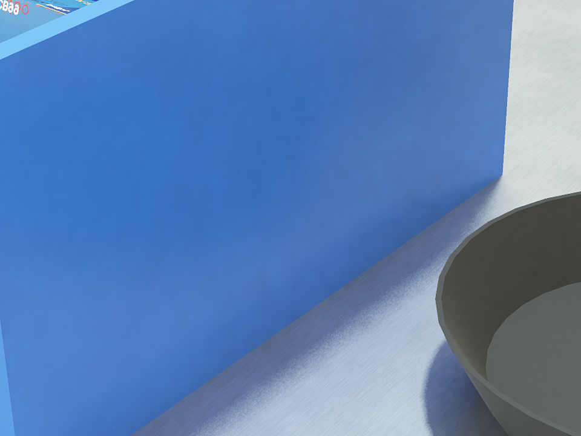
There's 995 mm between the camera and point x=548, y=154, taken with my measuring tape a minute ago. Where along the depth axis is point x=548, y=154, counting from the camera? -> 995 mm
